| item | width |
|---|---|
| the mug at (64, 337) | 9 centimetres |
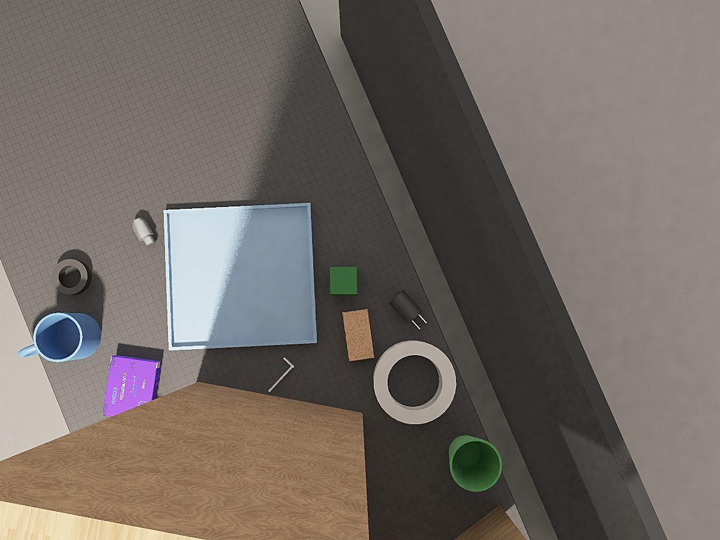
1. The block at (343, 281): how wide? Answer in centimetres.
3.9 centimeters
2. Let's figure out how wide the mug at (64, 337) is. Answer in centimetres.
9 centimeters
